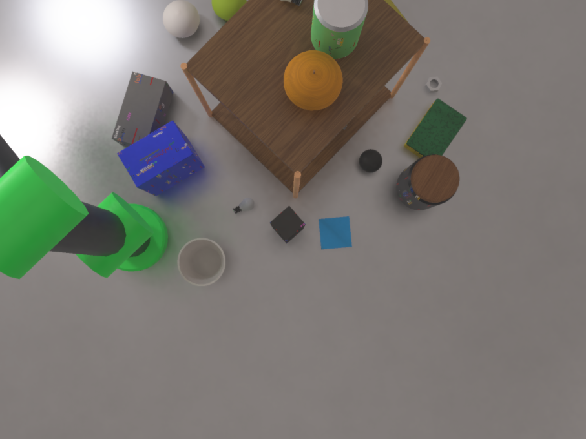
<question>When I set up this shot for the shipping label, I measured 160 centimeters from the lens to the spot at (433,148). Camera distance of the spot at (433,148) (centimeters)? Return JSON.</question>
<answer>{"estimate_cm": 160}</answer>
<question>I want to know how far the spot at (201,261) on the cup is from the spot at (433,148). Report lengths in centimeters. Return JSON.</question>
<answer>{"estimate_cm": 61.3}</answer>
